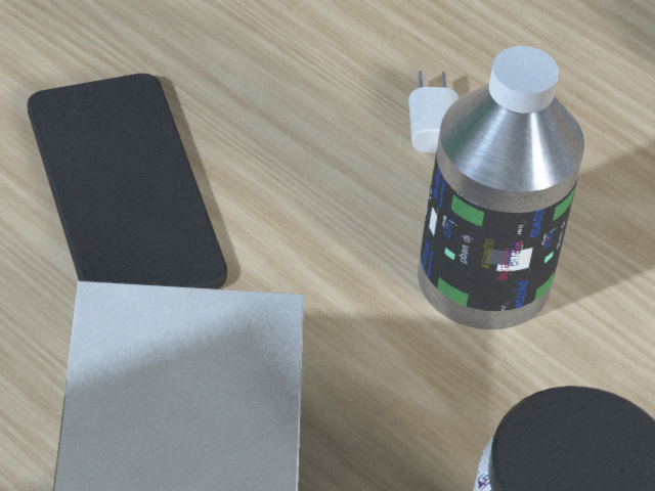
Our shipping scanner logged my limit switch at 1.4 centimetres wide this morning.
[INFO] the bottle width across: 6.6 centimetres
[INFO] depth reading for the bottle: 99.2 centimetres
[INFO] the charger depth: 113.6 centimetres
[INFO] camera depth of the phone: 111.1 centimetres
